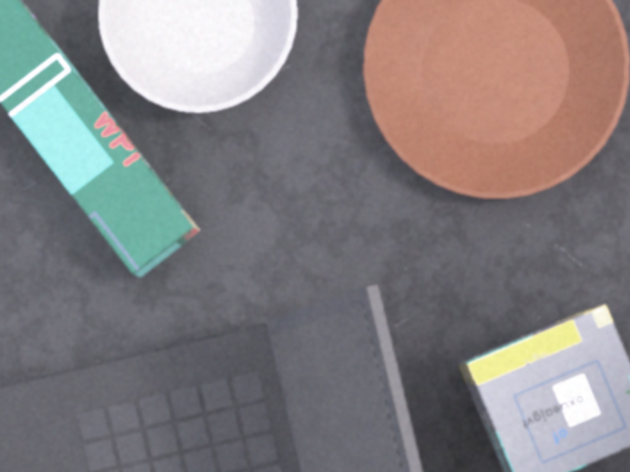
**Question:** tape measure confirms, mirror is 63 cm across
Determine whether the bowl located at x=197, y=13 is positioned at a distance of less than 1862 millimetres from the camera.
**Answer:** yes

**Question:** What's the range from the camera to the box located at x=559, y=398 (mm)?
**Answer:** 1066 millimetres

